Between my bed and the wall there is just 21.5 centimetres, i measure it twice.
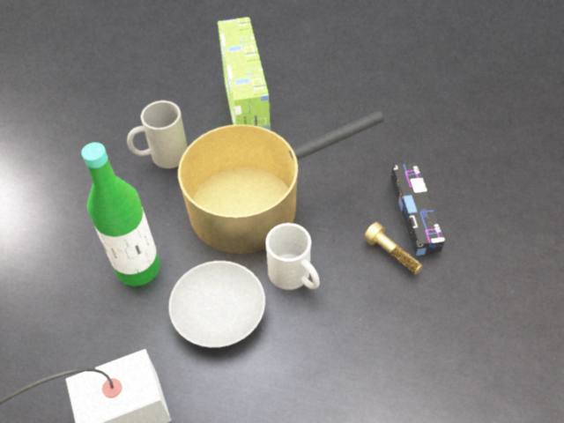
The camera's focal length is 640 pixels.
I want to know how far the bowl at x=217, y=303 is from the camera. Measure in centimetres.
Measured from the camera, the bowl at x=217, y=303 is 105.9 centimetres away.
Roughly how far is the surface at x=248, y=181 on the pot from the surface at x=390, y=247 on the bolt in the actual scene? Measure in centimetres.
The segment joining the surface at x=248, y=181 on the pot and the surface at x=390, y=247 on the bolt has a length of 29.7 centimetres.
